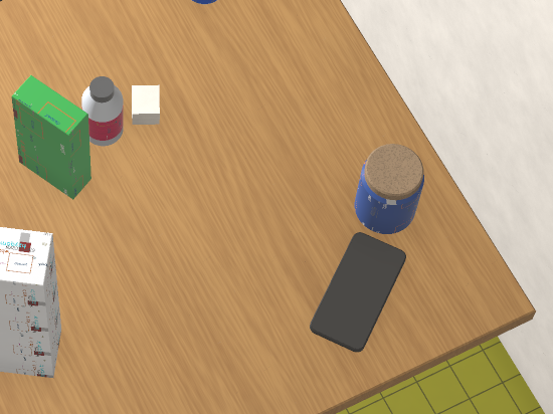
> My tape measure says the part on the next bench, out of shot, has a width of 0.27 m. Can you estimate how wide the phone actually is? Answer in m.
Approximately 0.07 m
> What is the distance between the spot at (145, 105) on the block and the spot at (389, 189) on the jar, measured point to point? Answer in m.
Approximately 0.34 m
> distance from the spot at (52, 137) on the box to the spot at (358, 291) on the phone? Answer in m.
Approximately 0.42 m
